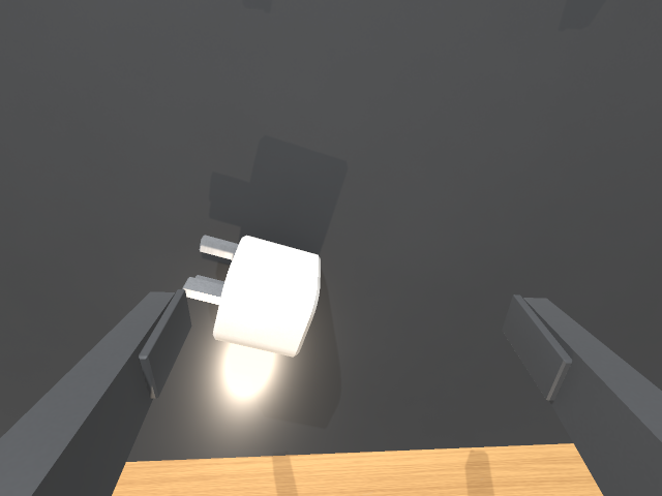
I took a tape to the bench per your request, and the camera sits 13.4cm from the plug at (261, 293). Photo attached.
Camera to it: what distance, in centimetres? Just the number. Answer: 13.4
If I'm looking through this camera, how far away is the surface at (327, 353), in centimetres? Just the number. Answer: 20
